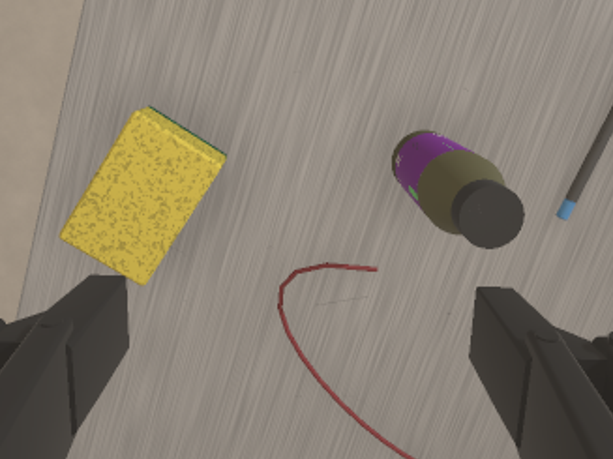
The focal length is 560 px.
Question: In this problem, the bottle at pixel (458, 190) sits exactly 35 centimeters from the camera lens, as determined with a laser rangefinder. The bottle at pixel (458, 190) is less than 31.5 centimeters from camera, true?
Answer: no

